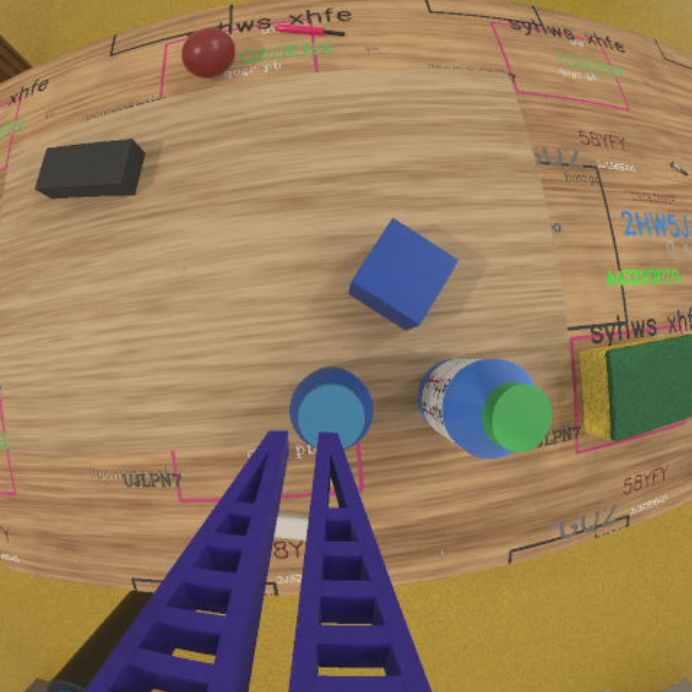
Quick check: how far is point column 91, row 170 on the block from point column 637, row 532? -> 167.2 cm
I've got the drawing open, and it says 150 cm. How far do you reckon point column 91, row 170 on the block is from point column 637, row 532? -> 150 cm
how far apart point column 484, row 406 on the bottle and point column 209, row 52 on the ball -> 26.6 cm
